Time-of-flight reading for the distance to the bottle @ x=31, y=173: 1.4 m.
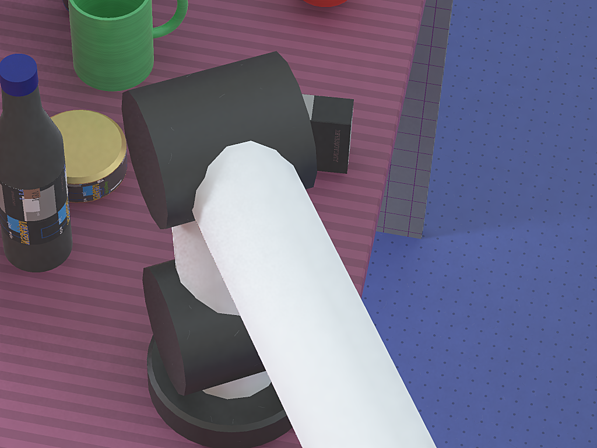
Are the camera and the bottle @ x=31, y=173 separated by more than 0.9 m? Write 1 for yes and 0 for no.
1
